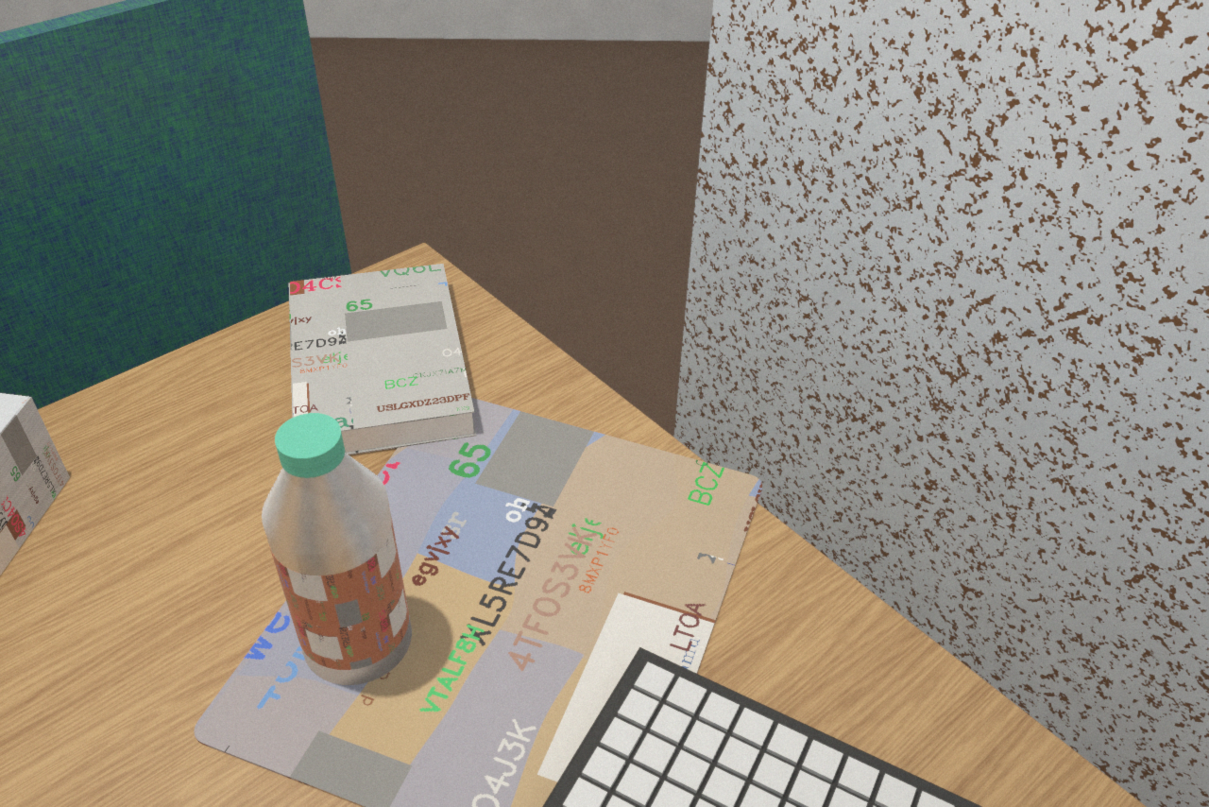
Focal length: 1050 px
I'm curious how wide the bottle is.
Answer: I'd estimate 5.8 cm.
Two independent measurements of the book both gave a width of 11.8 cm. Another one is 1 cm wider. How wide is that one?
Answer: That would be 12.8 cm.
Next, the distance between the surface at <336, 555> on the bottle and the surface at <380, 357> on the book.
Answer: I get 26.3 cm.
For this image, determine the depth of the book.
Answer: The depth is 74.2 cm.
